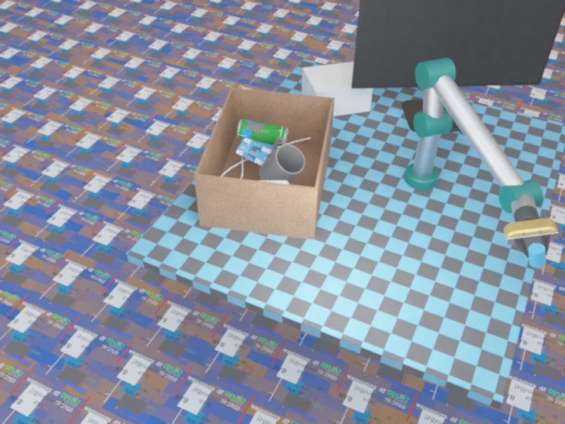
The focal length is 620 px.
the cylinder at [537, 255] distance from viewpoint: 4.3 feet
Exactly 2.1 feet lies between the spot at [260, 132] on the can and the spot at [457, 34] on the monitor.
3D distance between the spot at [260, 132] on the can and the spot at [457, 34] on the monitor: 2.1 feet
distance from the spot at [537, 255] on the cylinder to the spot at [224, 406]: 3.8 feet
